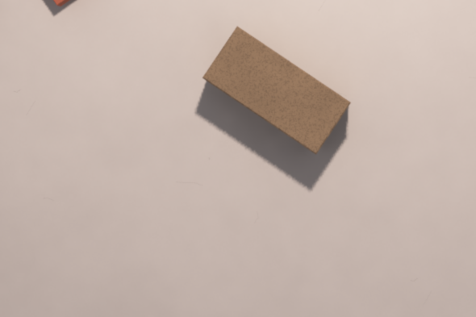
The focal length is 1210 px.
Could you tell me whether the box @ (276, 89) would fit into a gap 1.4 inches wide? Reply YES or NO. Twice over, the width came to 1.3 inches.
YES
